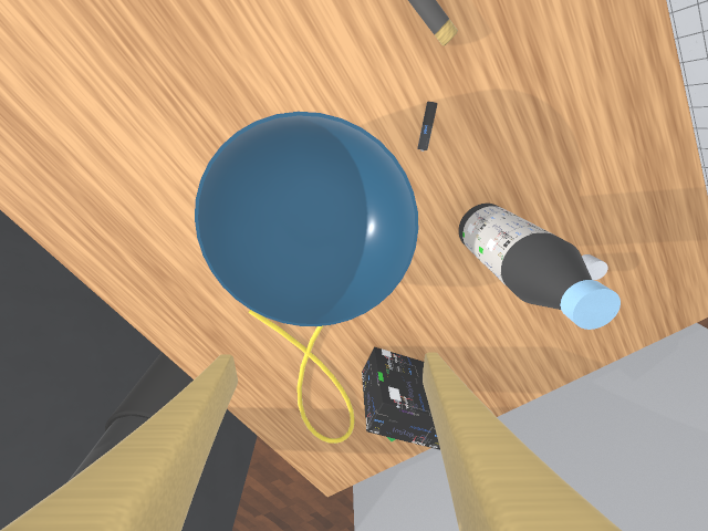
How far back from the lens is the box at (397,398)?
Roughly 14.2 inches
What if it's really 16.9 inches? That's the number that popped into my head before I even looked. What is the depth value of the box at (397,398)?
Roughly 14.2 inches
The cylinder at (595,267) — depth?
Roughly 14.9 inches
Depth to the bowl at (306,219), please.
Roughly 14.2 inches
